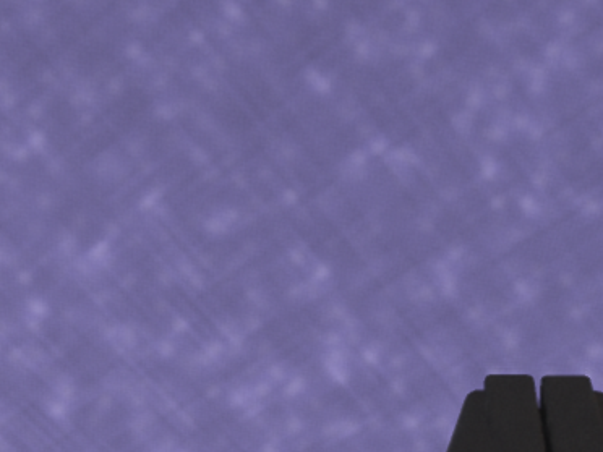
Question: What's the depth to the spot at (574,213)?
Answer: 22.9 cm.

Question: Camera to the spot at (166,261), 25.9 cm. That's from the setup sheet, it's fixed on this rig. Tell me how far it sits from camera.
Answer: 25.9 cm.

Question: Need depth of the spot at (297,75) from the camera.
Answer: 23.1 cm.

